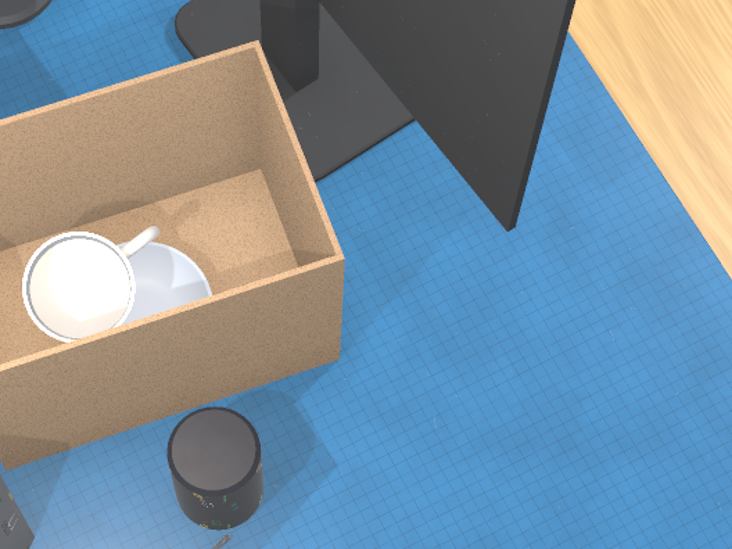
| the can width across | 0.07 metres |
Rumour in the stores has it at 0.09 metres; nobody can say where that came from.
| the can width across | 0.07 metres |
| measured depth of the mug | 1.52 metres |
